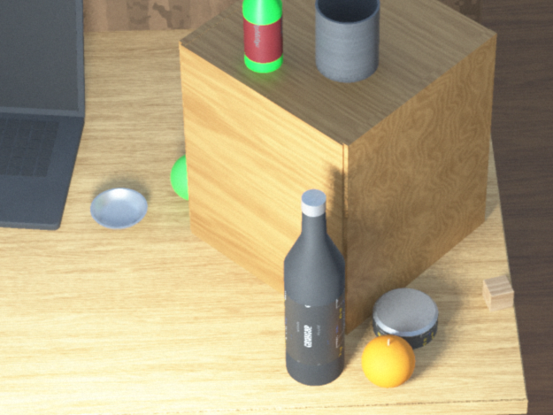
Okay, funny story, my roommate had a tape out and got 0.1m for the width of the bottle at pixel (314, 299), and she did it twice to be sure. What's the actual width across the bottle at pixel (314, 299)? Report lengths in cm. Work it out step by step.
Real size = 10.0 cm (as stated)
No estimate is needed, so the answer is 10.0 cm.
